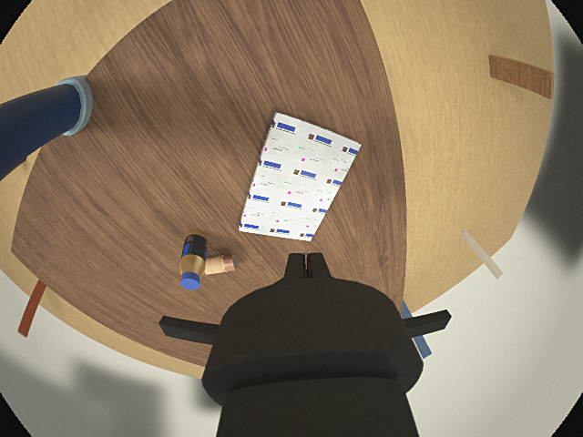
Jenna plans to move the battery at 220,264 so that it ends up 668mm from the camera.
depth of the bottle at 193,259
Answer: 297mm
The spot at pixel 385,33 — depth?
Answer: 739mm
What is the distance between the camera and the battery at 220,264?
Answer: 377mm
